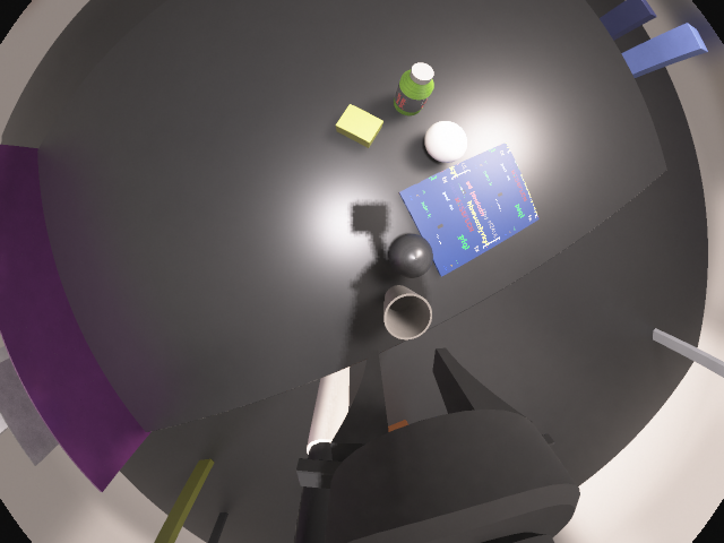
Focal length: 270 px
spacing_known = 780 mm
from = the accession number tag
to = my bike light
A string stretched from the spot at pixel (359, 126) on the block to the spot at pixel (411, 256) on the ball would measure 208 mm.
